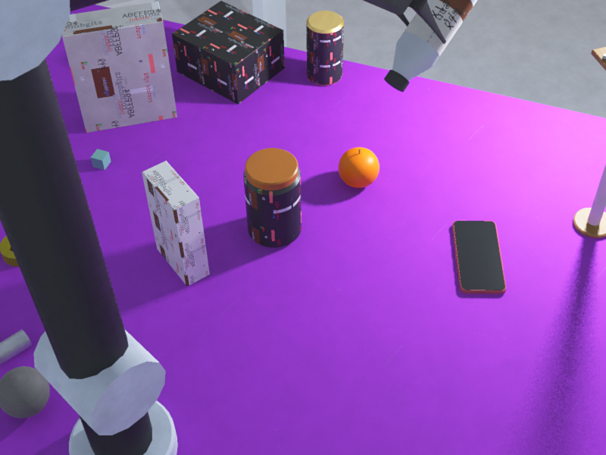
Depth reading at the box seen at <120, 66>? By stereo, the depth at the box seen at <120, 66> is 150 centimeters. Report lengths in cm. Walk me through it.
Depth = 150.0 cm (from the question)
Answer: 150.0 cm
